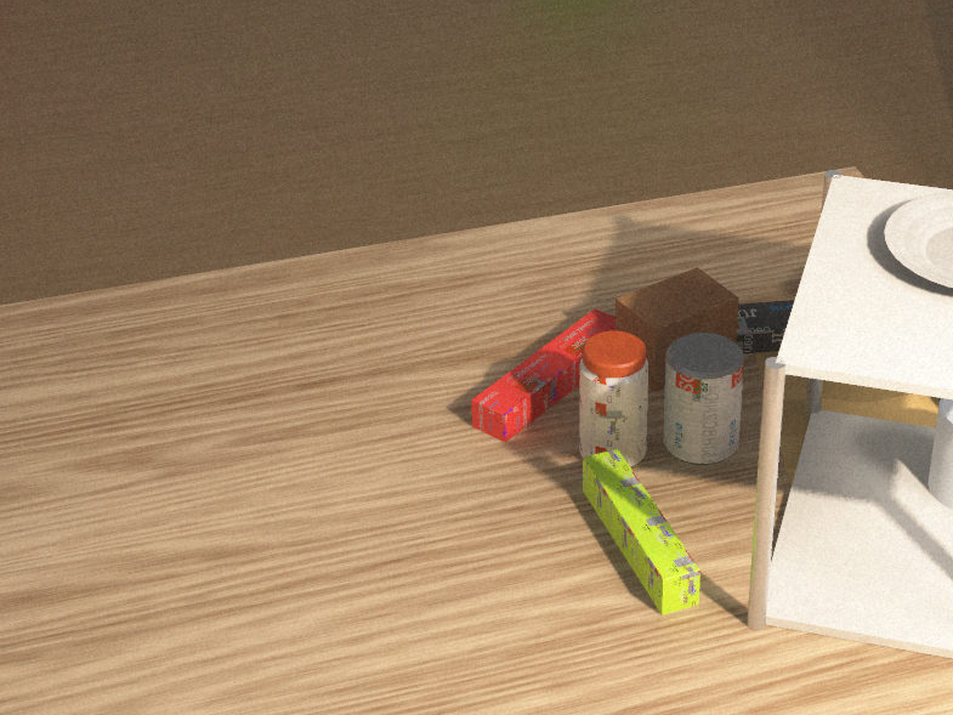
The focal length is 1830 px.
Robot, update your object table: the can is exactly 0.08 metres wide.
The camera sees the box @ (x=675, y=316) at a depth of 2.04 metres.
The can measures 0.08 metres across.
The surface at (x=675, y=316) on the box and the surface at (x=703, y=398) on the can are 0.16 metres apart.
